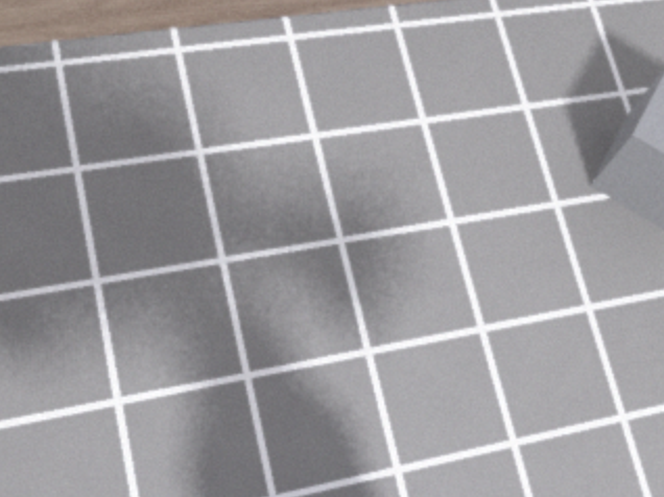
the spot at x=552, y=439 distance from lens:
10.6 in
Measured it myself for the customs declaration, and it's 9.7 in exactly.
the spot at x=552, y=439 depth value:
9.7 in
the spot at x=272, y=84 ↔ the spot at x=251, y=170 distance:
1.2 in
